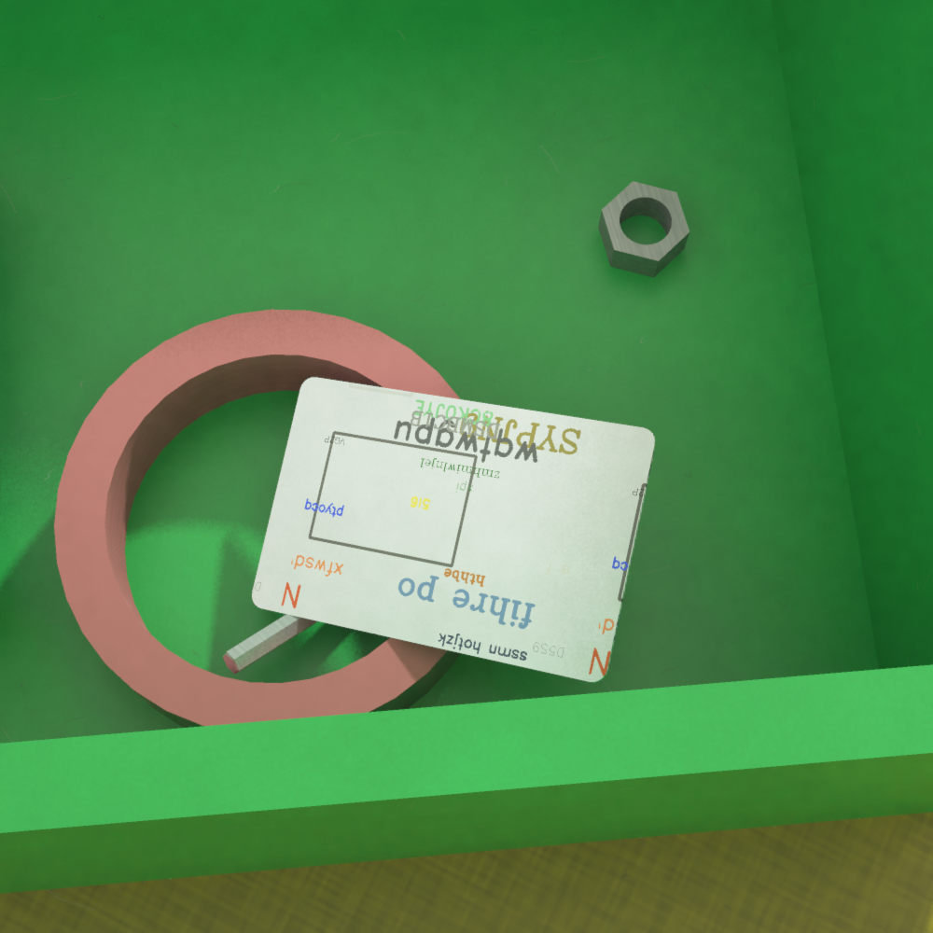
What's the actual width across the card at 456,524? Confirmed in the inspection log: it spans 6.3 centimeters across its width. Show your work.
Physical size = 6.3 cm (as stated)
So the width is 6.3 cm.
